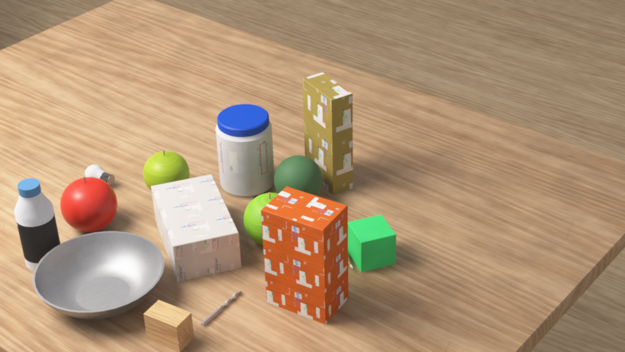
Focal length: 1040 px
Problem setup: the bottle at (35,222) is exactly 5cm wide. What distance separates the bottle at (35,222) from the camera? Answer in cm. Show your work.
Actual span: about 5.0 cm (your figure)
Edges: (17, 227), (55, 219)
Apparent span = sqrt((55 - 17)^2 + (227 - 219)^2) = 39 px
Distance = focal length * actual span / apparent span = 1040 * 5.0 / 39 = 133.3 cm
